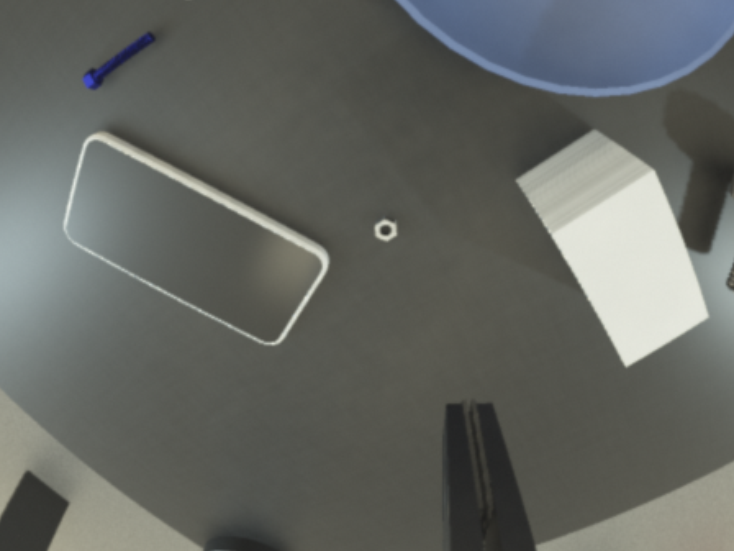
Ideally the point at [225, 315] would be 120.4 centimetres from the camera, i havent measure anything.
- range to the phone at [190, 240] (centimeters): 23.5
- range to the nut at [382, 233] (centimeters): 23.4
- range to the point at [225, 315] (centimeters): 25.7
